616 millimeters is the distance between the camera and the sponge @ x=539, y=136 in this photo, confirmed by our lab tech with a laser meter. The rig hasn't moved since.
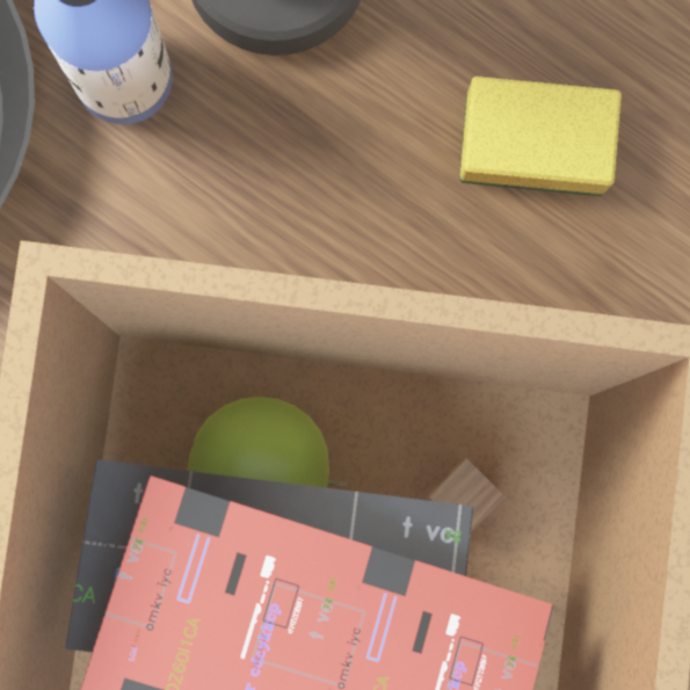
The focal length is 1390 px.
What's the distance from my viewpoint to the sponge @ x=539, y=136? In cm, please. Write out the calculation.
Distance ≈ 61.6 cm (as stated)
There's nothing to calculate: the depth is 61.6 cm.
